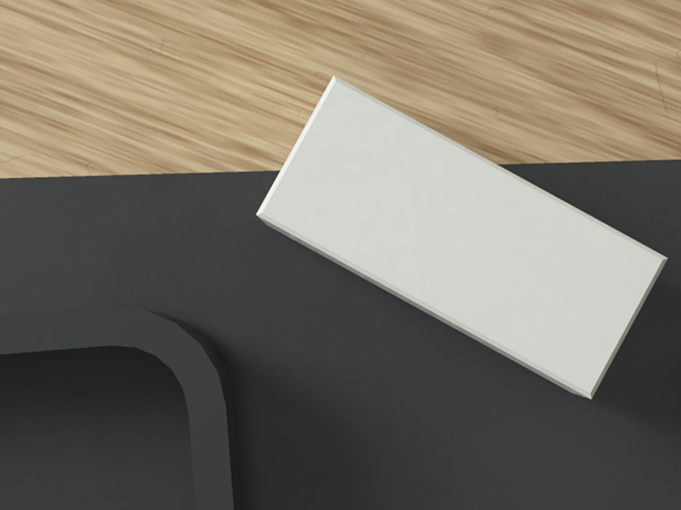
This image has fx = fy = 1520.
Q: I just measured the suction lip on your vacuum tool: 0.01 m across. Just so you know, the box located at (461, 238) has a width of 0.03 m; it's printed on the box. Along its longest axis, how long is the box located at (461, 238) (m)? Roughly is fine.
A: 0.07 m
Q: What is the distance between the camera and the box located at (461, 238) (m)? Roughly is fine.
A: 0.28 m
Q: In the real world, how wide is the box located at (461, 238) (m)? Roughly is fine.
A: 0.03 m
